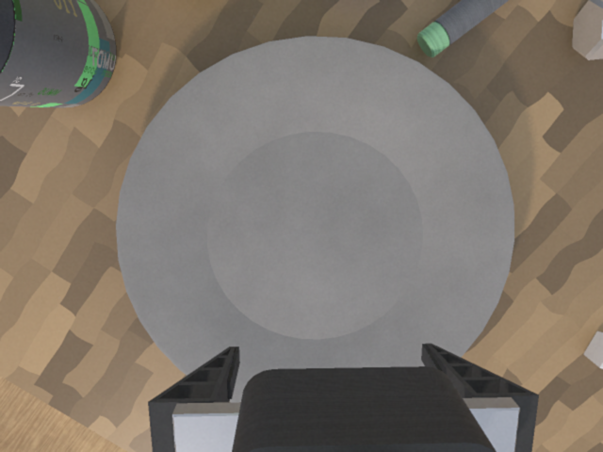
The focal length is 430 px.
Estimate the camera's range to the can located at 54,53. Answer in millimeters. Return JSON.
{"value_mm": 204}
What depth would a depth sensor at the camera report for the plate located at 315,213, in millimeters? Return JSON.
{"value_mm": 298}
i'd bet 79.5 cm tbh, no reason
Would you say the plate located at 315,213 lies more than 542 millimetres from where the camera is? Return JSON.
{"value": false}
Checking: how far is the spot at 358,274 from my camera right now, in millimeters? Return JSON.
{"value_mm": 309}
